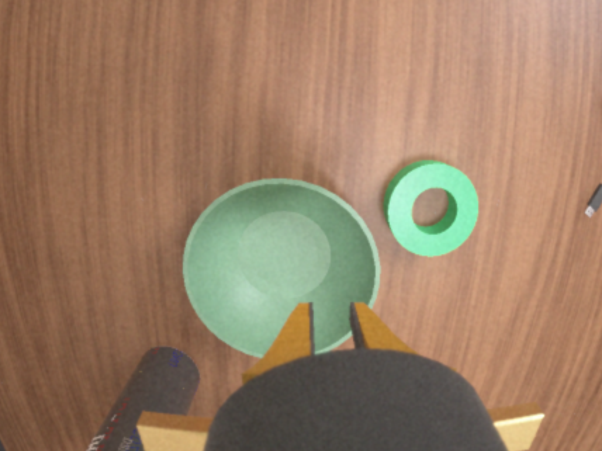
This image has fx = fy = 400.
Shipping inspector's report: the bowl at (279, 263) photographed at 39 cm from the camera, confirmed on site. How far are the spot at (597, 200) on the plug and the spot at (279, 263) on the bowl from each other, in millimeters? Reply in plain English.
I get 356 millimetres.
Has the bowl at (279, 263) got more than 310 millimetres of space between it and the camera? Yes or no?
Yes
